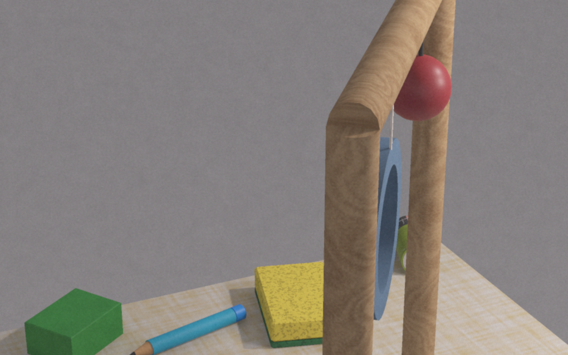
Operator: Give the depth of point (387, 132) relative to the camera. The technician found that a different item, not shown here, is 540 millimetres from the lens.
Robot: 3931 millimetres from the camera.
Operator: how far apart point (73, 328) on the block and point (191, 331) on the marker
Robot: About 101 millimetres apart.
